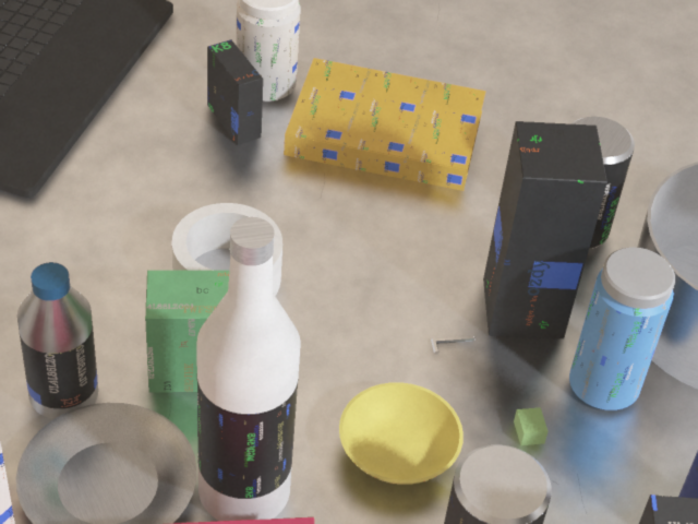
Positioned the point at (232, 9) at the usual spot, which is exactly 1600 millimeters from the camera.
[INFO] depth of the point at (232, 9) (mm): 1600
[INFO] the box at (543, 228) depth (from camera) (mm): 1191
